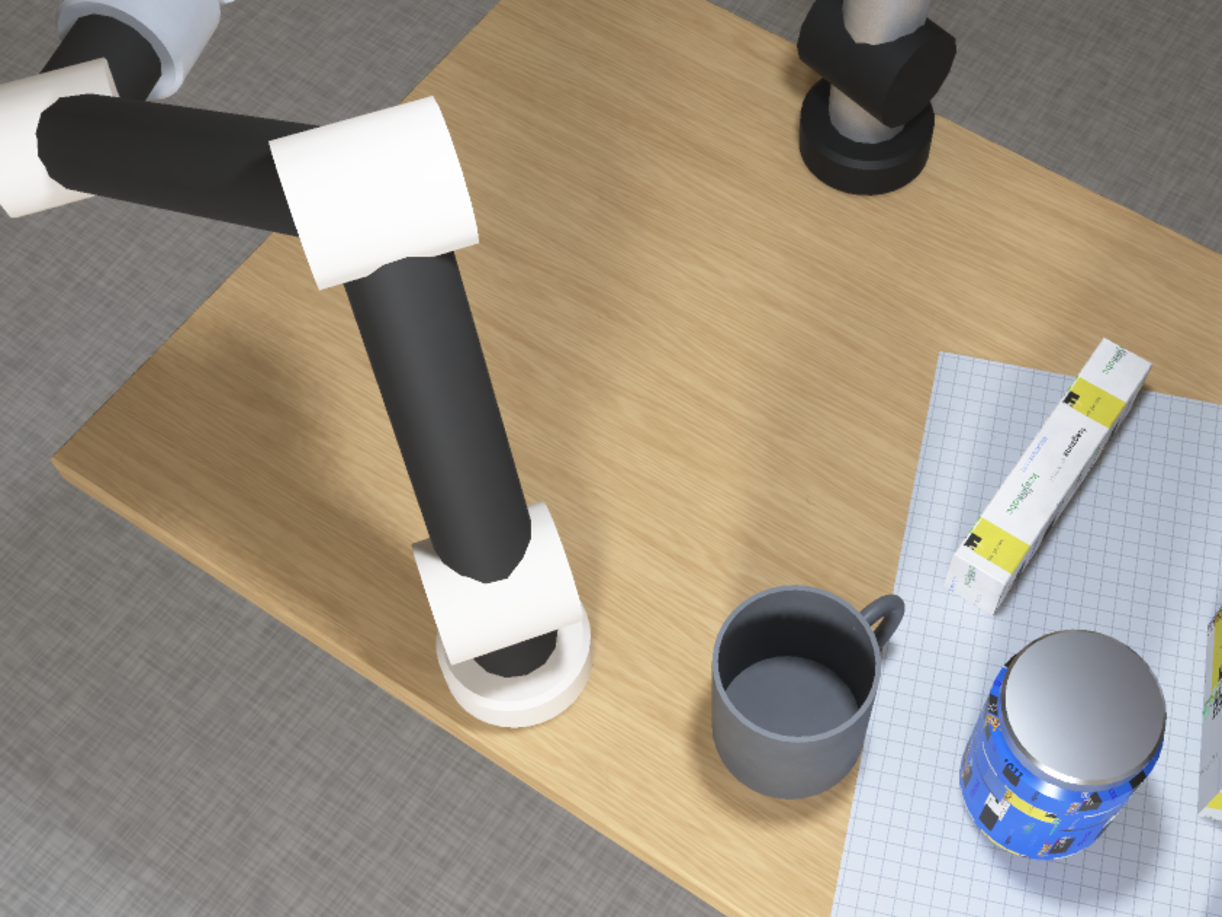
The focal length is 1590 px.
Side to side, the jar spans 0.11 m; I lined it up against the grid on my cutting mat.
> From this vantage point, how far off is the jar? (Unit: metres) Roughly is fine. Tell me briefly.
1 m.
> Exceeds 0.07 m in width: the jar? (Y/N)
Y
